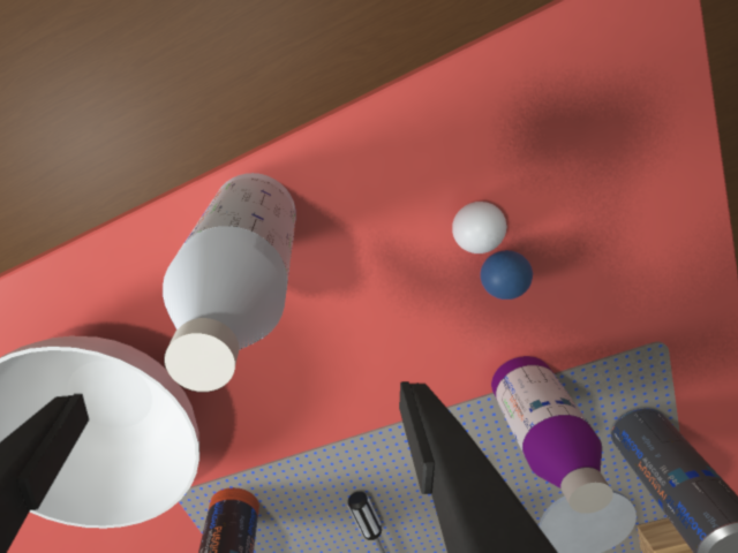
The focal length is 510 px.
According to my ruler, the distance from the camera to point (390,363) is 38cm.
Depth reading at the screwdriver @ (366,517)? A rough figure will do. 42cm
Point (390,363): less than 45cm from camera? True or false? true
